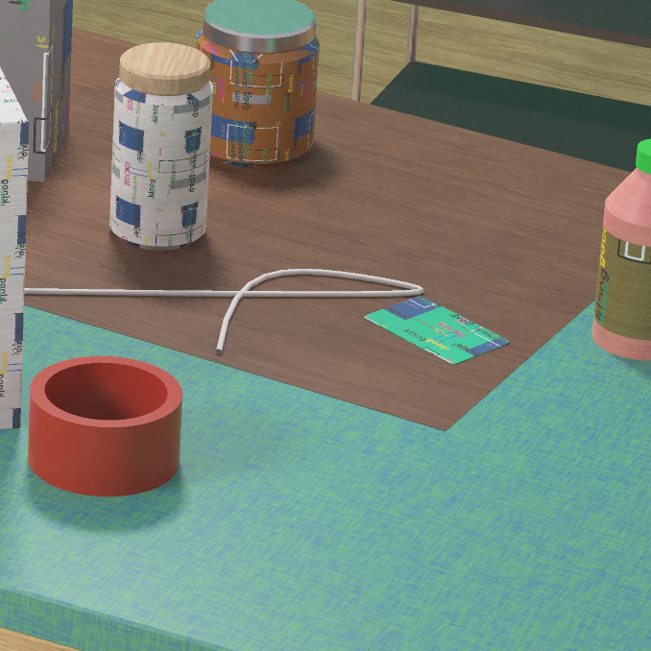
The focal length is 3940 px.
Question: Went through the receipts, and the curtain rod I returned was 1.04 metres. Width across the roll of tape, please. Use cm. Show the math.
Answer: Distance ≈ 241.0 cm
Opposite edges: (29, 424), (181, 428)
Size in pixels = √((181 − 29)² + (428 − 424)²) = 152 px
True size = distance × size in pixels / focal length = 241.0 × 152 / 3940 = 9.3 cm
